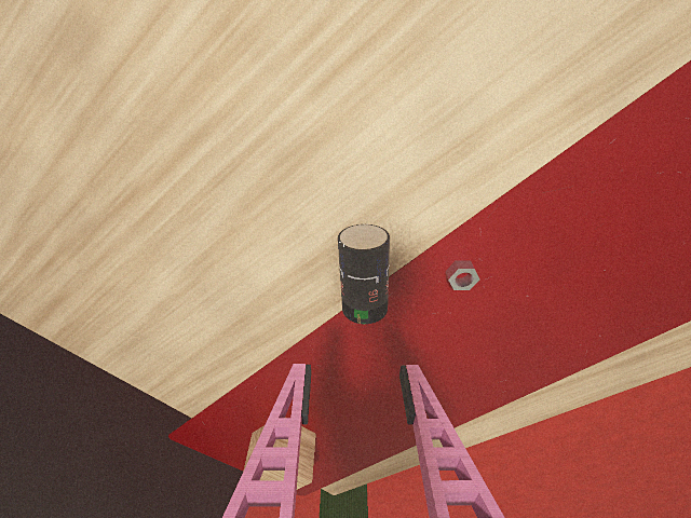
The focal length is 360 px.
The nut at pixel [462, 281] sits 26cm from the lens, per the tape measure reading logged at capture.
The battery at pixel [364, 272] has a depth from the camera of 22cm.
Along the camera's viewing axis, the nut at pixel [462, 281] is 26cm out.
